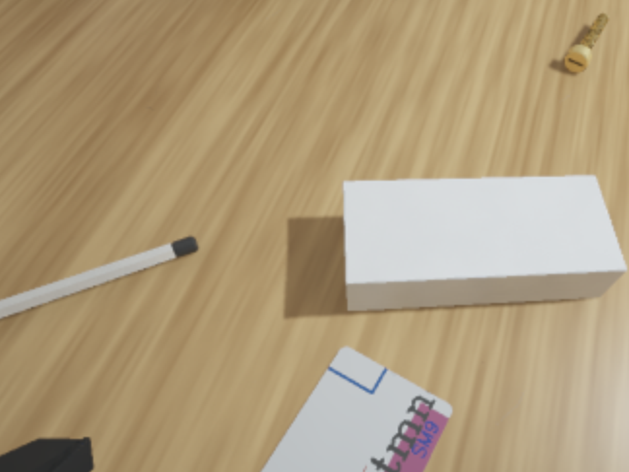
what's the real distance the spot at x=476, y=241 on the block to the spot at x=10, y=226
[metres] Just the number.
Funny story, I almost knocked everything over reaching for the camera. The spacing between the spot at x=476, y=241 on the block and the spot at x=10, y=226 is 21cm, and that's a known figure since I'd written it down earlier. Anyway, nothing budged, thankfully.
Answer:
0.21
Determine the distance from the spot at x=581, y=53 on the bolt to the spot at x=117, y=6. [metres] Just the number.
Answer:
0.284
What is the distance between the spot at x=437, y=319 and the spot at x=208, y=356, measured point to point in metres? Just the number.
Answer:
0.097
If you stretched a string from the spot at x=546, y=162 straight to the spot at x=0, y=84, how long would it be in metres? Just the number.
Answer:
0.296
